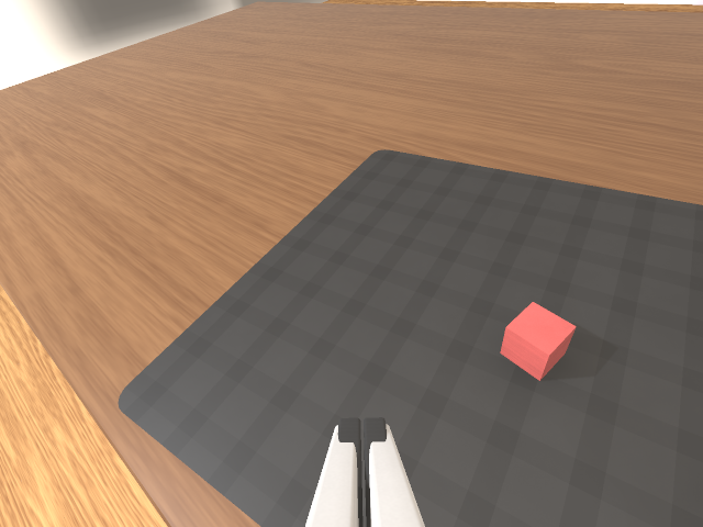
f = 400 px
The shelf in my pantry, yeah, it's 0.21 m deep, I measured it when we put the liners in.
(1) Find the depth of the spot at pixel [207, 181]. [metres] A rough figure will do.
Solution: About 0.56 m
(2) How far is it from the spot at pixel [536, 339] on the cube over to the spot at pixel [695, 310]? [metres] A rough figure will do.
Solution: About 0.15 m
